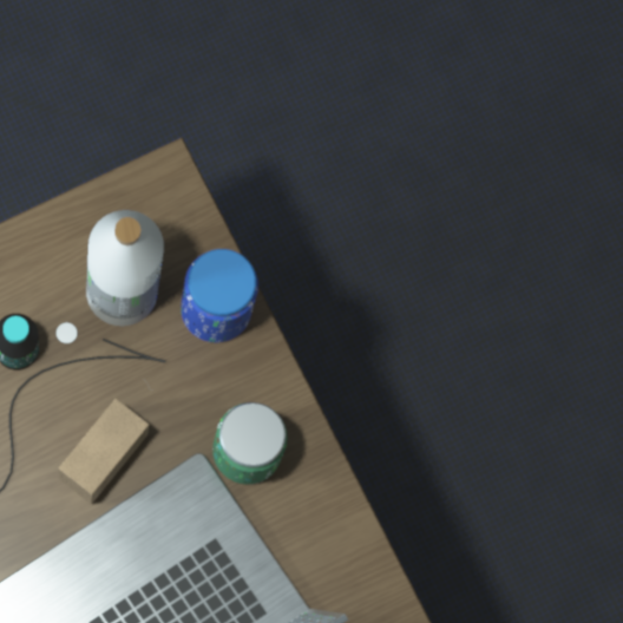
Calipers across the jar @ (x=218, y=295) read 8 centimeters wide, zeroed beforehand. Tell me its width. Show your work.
Actual size ≈ 8.0 cm (given)
So the width is 8.0 cm.
